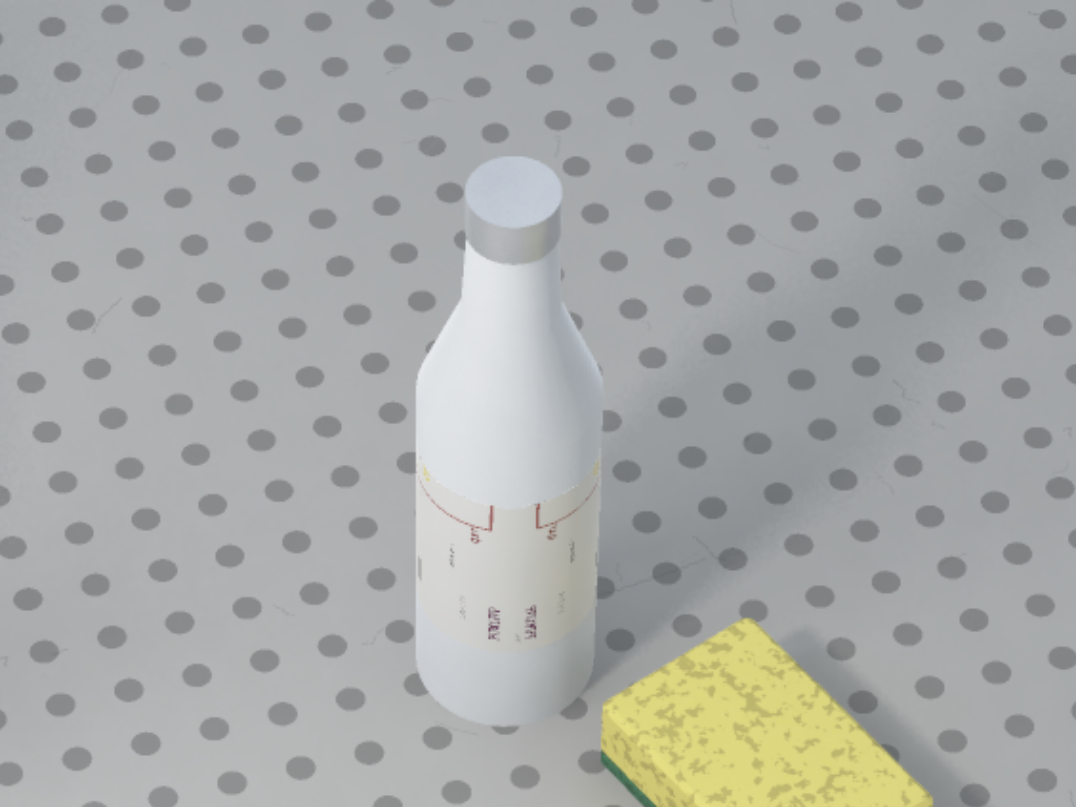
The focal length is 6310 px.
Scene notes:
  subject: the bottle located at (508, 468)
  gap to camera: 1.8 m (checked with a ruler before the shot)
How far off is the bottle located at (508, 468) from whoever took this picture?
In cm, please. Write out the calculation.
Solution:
Depth = 180.0 cm (your figure)
So the depth is 180.0 cm.
